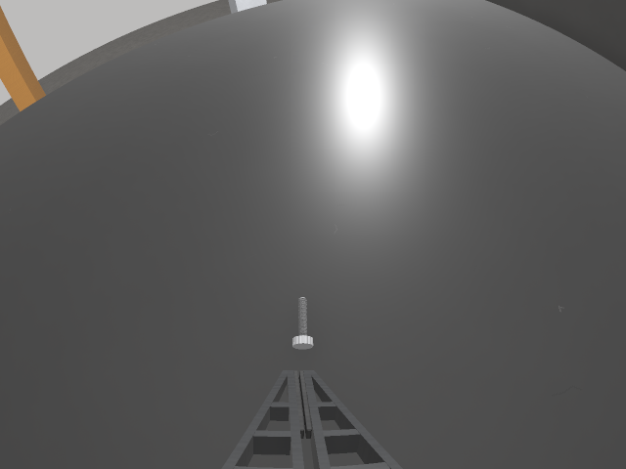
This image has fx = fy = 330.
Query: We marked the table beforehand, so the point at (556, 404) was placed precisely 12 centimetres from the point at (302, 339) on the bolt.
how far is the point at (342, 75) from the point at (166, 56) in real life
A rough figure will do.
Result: about 26 centimetres
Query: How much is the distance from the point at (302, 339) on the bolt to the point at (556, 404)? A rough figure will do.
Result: 12 centimetres
